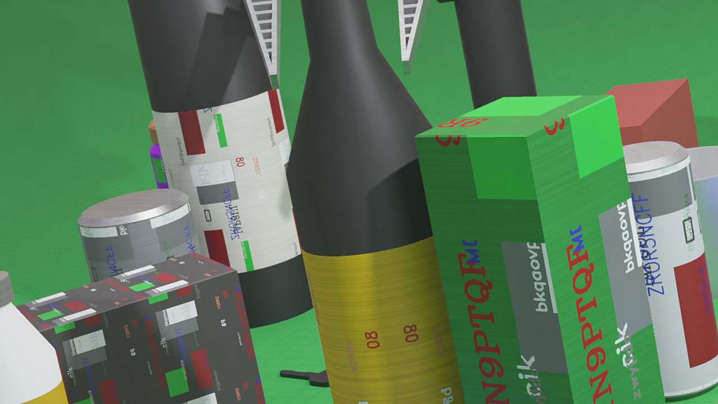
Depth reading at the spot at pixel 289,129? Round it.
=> 205 cm
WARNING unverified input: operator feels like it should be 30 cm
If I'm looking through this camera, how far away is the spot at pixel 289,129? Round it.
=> 205 cm
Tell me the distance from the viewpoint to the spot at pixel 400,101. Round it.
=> 95 cm
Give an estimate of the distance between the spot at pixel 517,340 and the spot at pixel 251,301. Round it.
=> 51 cm
